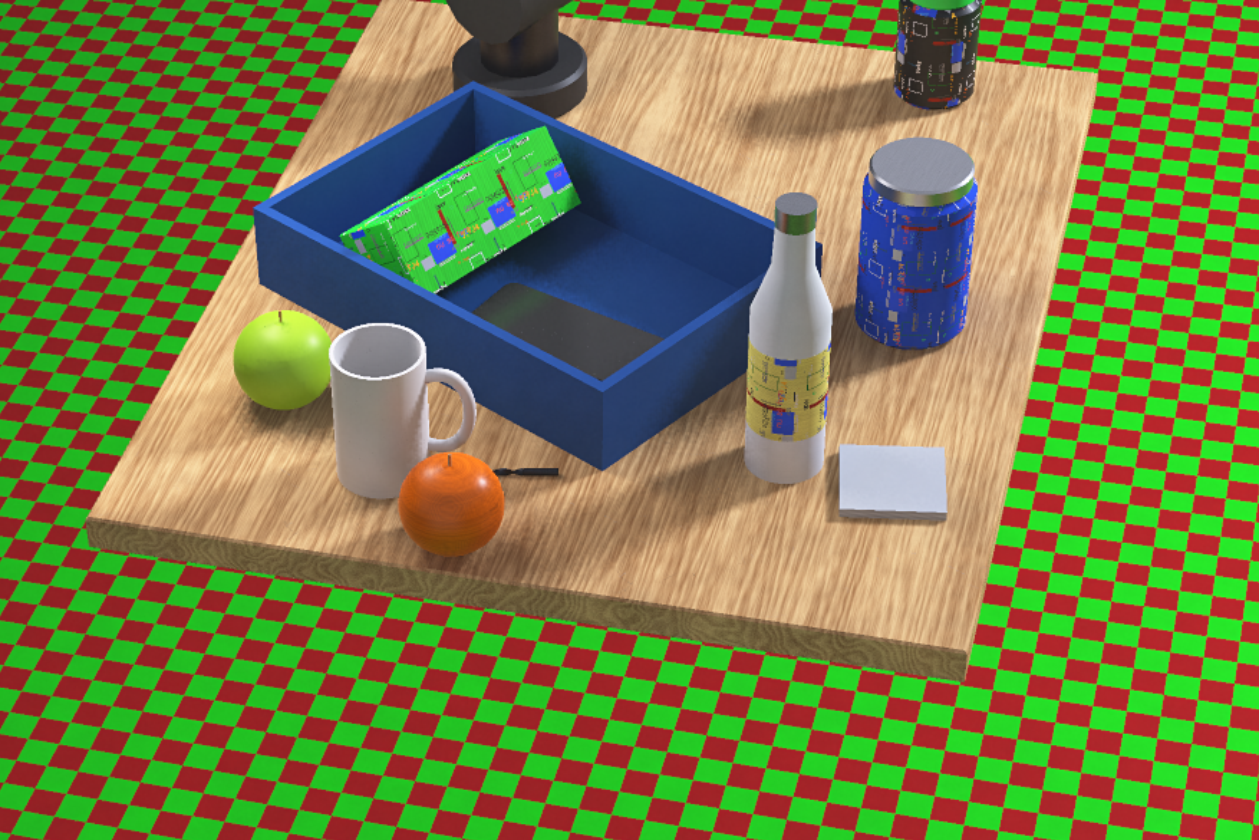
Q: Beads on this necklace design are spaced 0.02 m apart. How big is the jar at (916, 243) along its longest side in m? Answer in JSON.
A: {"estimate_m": 0.17}
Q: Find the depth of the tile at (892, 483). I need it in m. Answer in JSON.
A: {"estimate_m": 2.35}
